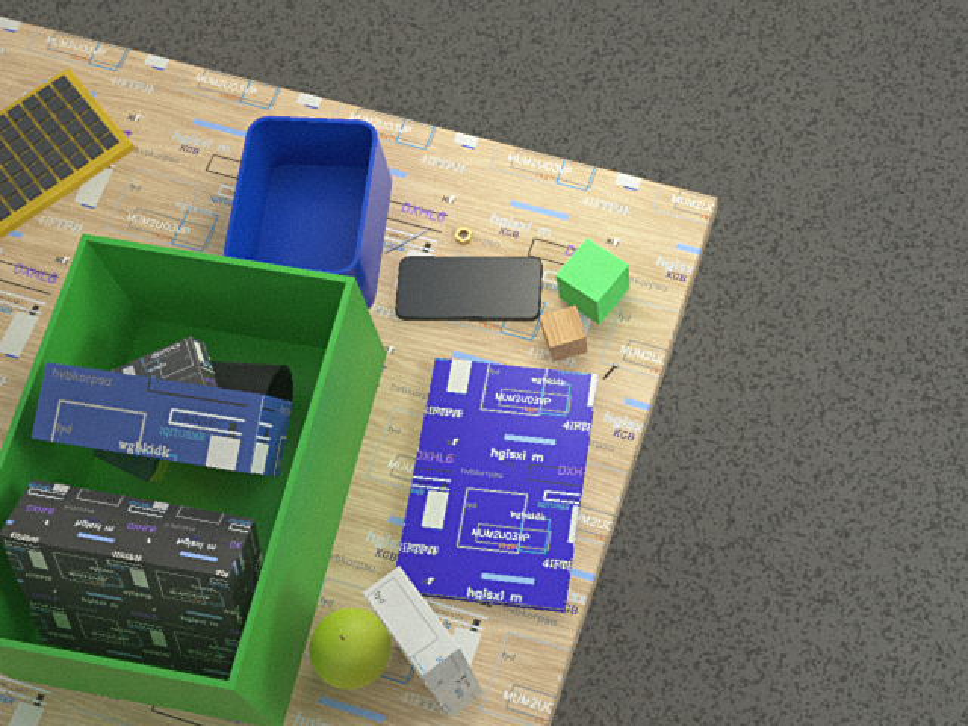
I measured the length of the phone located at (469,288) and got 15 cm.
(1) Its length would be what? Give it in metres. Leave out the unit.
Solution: 0.15
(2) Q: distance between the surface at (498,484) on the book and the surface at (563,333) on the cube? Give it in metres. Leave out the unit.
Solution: 0.17
